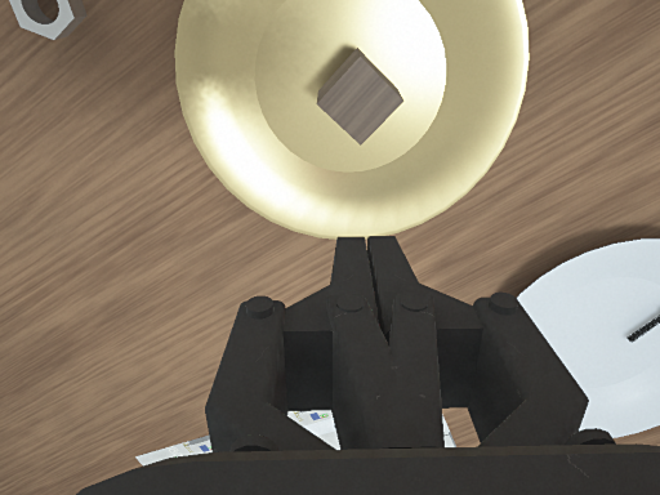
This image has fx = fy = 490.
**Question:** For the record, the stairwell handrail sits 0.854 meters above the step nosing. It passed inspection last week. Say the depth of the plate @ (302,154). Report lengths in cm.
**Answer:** 32.8 centimetres

